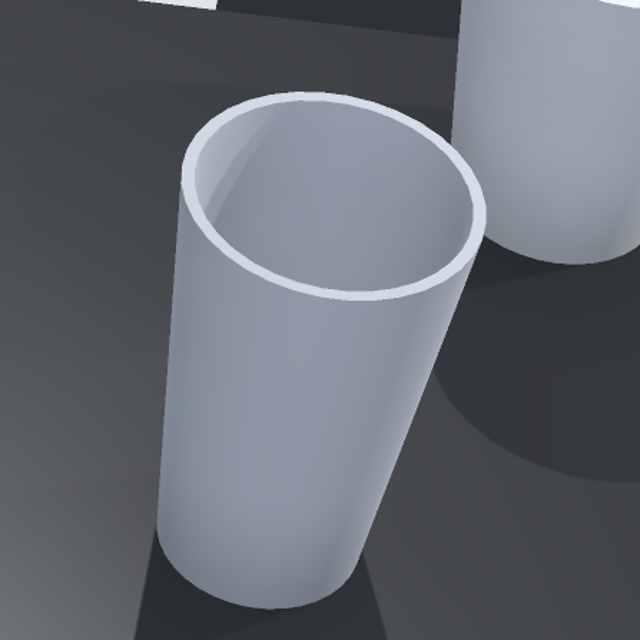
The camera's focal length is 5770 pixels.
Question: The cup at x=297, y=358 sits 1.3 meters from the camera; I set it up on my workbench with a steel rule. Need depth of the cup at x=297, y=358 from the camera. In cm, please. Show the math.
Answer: Distance = 130.0 cm (from the question)
No estimate is needed, so the answer is 130.0 cm.
